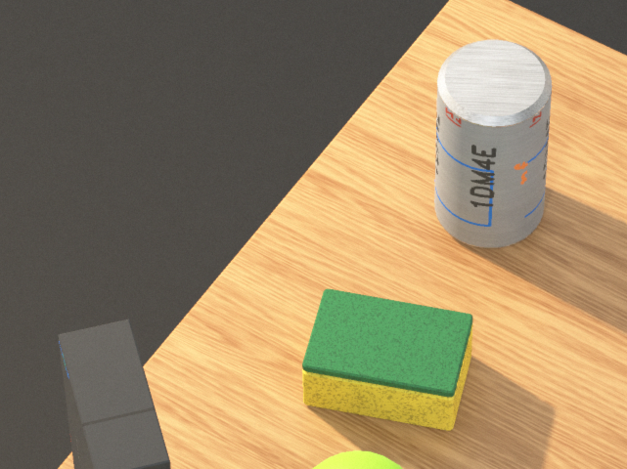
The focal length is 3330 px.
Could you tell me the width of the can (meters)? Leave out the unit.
0.06
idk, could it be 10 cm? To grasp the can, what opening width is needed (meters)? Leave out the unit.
0.06
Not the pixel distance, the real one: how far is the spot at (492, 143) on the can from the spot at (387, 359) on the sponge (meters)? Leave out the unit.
0.14
